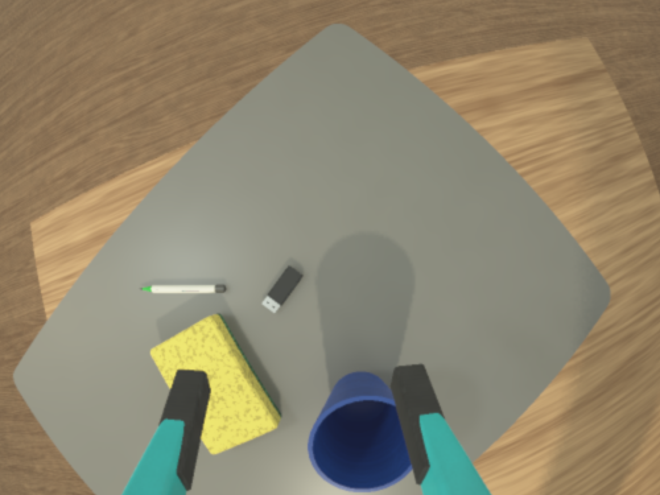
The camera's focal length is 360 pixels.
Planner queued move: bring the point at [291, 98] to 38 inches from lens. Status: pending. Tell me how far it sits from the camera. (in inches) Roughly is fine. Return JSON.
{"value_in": 13}

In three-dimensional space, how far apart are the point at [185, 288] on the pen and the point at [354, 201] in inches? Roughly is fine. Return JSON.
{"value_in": 7}

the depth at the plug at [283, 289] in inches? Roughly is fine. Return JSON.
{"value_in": 12}

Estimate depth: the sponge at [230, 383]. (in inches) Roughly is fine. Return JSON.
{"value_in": 11}

